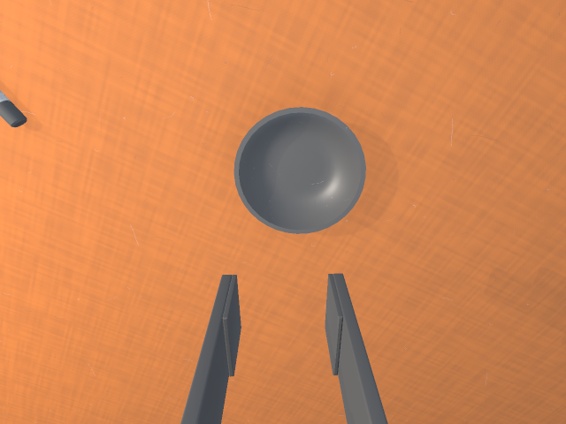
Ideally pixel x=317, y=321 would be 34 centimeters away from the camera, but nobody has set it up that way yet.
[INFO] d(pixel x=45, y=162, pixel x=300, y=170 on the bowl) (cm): 17.9
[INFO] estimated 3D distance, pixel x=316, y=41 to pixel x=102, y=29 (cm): 12.6
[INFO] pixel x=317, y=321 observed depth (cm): 27
